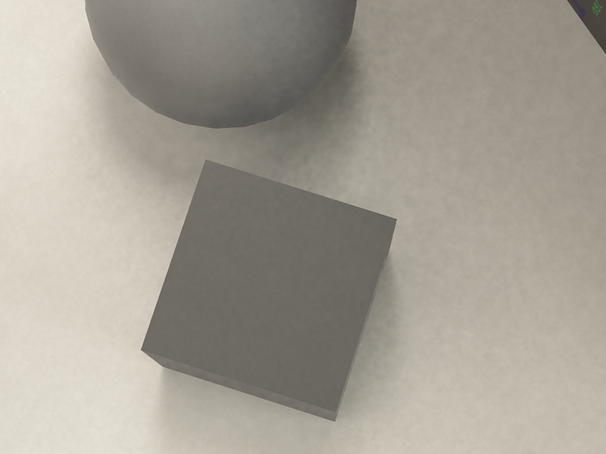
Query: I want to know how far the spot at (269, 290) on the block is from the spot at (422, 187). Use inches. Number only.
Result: 2.3
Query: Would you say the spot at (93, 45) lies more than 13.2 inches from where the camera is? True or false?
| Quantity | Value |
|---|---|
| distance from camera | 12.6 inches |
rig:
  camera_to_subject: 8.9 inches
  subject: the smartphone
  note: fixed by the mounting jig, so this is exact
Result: False
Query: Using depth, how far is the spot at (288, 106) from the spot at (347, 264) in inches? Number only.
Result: 1.4
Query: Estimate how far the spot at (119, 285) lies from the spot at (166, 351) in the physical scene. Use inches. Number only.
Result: 1.7
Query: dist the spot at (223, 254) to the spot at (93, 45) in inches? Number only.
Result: 2.7
